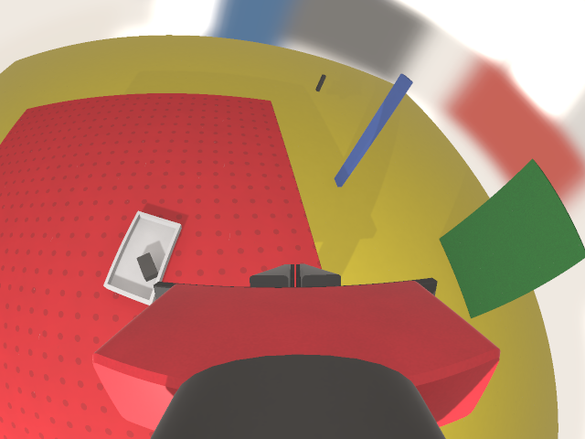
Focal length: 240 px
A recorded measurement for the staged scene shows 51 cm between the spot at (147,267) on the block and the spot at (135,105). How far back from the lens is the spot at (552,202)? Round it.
90 cm.
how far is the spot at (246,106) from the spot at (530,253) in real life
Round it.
198 cm.
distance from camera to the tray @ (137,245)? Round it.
34 cm.
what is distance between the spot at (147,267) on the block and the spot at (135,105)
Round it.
51 cm.
